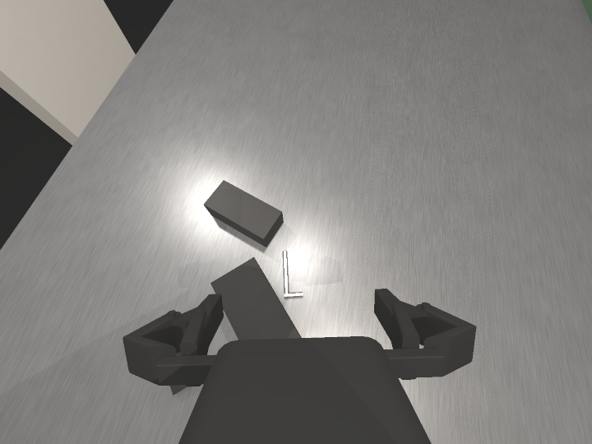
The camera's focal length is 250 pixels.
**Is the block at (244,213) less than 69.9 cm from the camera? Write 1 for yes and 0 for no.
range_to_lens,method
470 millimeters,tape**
1

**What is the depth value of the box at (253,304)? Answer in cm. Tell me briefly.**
That's 35.4 cm.

